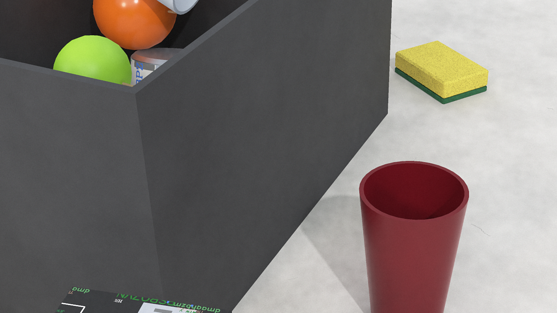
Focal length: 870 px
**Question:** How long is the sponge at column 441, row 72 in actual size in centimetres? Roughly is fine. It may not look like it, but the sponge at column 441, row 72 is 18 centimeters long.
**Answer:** 18 centimeters

